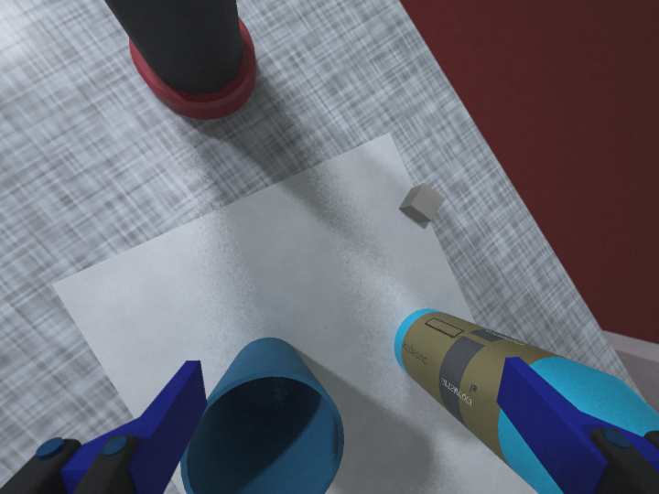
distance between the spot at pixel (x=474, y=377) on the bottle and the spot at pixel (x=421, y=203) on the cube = 14.2 centimeters
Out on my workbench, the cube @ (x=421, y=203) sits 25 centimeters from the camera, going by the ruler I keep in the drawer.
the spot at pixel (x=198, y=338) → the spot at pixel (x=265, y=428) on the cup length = 8.9 centimeters
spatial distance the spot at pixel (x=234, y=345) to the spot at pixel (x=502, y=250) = 28.5 centimeters
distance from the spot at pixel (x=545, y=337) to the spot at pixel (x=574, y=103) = 146.1 centimeters
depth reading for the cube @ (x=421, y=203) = 25 centimeters
